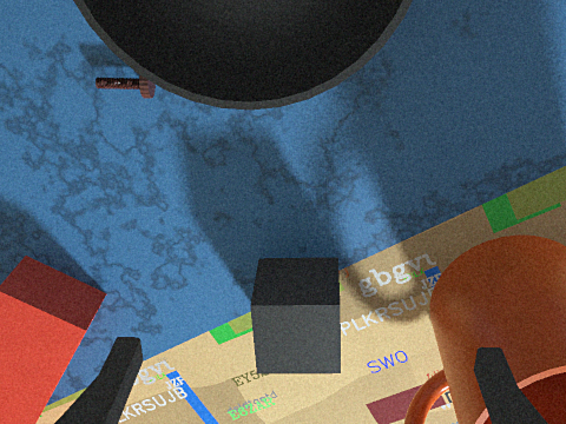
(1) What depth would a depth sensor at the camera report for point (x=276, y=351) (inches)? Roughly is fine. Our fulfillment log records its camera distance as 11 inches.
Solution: According to the information above, 11 inches.
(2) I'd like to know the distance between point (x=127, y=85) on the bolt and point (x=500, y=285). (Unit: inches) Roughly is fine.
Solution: 7 inches
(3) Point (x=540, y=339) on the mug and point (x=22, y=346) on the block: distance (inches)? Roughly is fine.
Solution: It comes to 10 inches.
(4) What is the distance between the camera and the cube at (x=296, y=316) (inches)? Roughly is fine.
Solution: The camera is 11 inches from the cube at (x=296, y=316).
